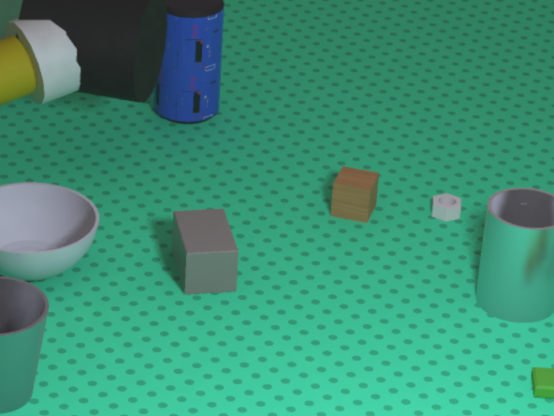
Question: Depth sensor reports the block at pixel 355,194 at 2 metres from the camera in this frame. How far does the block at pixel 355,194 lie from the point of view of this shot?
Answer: 2 metres.

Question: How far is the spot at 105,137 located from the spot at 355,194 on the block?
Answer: It comes to 0.28 metres.

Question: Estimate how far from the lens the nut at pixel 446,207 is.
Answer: Depth: 2.02 metres.

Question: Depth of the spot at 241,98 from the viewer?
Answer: 2.21 metres.

